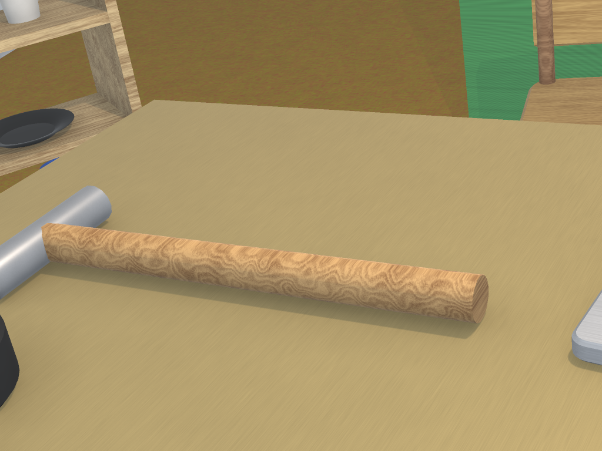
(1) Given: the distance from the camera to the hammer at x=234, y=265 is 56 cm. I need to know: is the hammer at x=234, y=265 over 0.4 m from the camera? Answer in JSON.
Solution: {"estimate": true}
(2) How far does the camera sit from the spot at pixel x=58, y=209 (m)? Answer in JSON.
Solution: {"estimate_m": 0.654}
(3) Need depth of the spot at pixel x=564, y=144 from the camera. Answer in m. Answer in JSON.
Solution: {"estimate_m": 0.685}
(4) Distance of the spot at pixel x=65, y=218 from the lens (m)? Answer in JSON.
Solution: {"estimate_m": 0.649}
